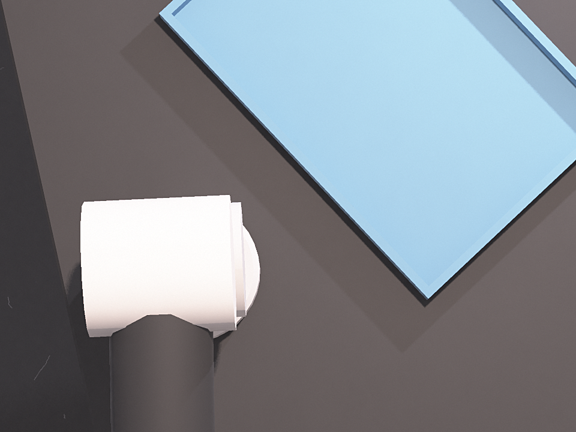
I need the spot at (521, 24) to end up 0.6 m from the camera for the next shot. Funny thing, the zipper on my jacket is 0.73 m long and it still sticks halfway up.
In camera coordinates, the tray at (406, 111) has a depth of 2 m.
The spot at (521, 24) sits 1.9 m from the camera.
